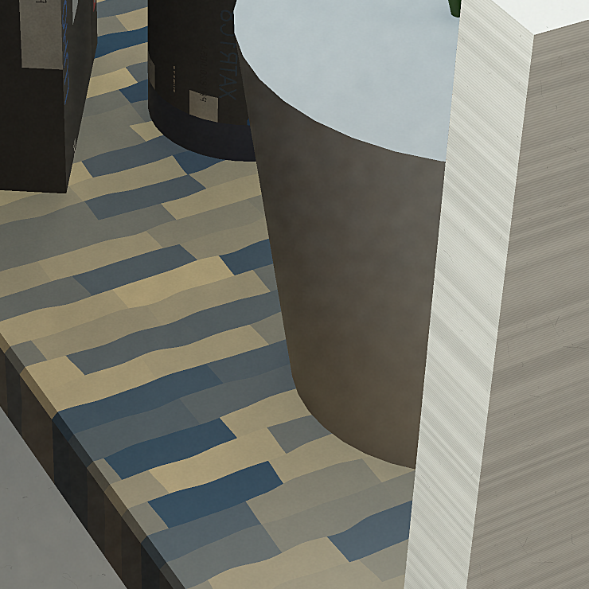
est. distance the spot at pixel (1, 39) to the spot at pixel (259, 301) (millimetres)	117
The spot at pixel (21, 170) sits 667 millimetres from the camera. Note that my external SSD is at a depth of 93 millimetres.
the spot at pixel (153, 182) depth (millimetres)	679
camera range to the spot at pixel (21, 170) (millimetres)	667
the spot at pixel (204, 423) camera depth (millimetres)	592
